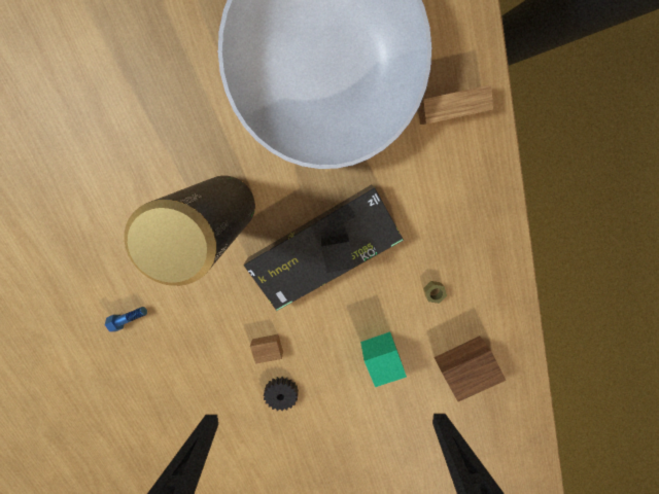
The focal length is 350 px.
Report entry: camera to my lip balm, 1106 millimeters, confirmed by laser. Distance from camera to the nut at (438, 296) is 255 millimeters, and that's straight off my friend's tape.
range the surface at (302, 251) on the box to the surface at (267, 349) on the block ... 84 millimeters
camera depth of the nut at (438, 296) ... 255 millimeters
